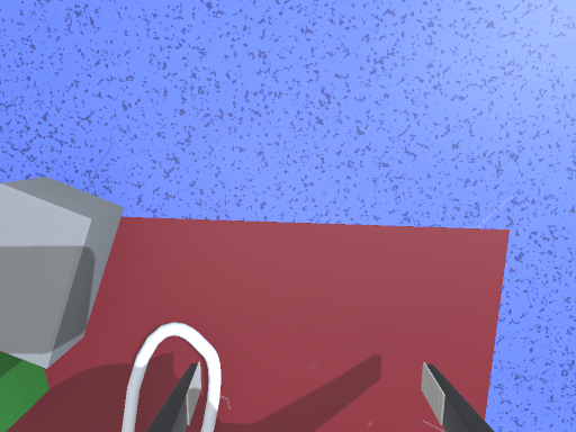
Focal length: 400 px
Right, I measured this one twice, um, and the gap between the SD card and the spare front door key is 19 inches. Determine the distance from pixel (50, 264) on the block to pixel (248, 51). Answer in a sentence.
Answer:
That's roughly 4.2 inches.
